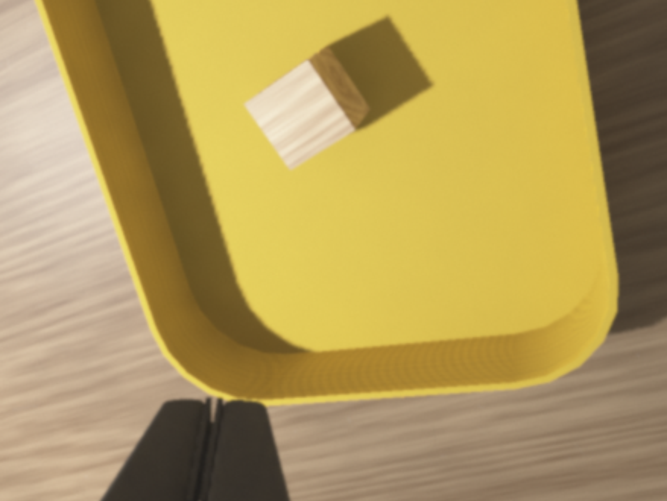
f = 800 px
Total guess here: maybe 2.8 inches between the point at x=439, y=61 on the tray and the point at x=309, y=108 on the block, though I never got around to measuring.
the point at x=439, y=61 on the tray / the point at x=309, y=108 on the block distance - 2.1 inches
